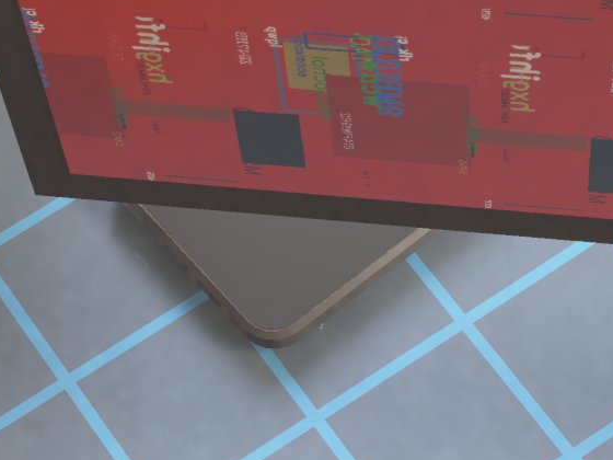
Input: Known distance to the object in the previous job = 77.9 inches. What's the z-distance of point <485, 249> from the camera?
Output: Its depth is about 25 inches.
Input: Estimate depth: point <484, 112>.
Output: Roughly 17.7 inches.
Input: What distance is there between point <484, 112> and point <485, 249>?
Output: Around 7.4 inches, point to point.
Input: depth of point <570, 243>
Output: It's about 25 inches away.
